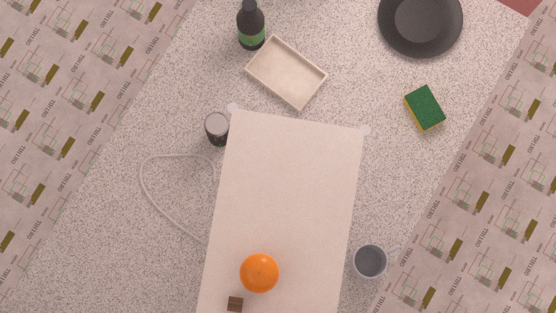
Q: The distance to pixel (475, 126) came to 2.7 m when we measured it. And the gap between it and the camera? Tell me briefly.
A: It's 2.7 m away.
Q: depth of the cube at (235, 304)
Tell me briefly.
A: Depth: 1.3 m.
